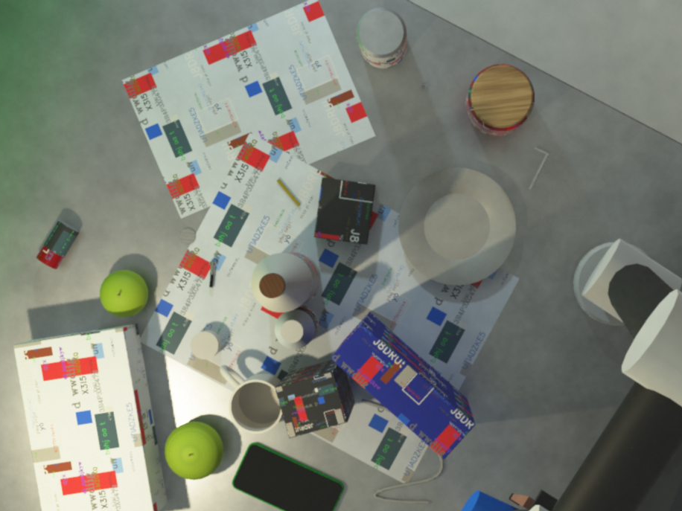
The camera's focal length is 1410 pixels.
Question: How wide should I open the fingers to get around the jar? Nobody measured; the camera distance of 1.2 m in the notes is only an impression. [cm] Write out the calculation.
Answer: Distance from the camera ~ 186.7 cm
Opposite edges: (473, 125), (524, 74)
Apparent span = sqrt((524 - 473)**2 + (125 - 74)**2) = 72 px
Actual span = distance from the camera * apparent span / focal length = 186.7 * 72 / 1410 = 9.5 cm
